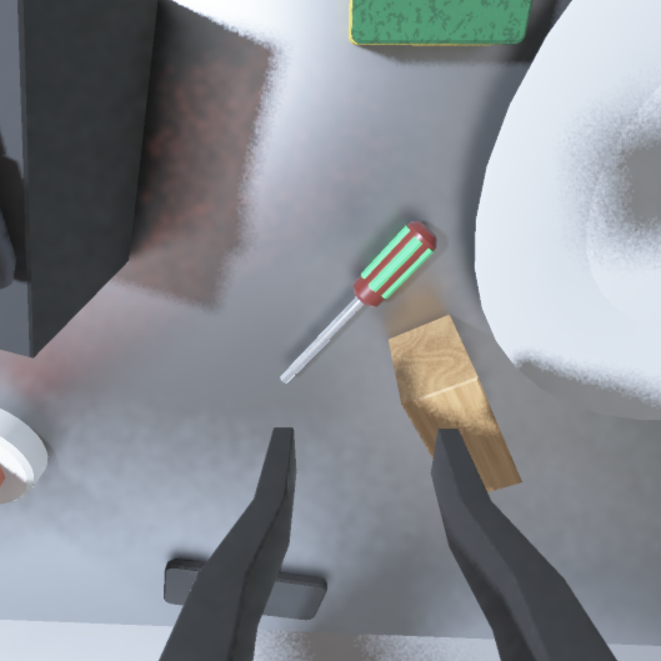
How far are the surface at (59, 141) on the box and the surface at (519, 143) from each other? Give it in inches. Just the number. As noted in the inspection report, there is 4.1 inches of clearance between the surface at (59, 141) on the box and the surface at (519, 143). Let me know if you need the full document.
4.1

